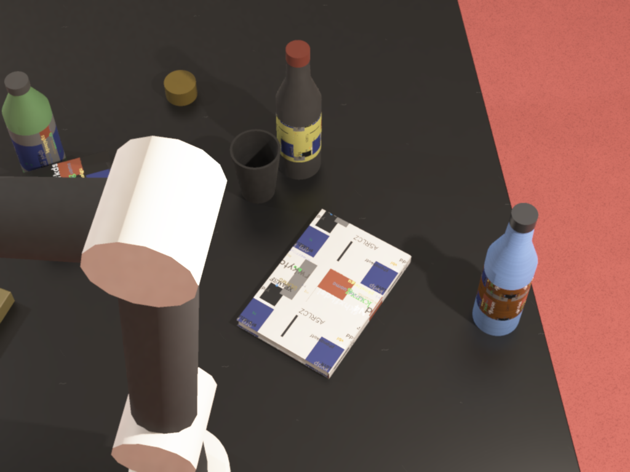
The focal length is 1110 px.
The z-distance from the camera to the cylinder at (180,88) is 1.6m.
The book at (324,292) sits 1.4m from the camera.
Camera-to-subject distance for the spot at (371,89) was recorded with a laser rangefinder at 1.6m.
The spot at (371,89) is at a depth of 1.6m.
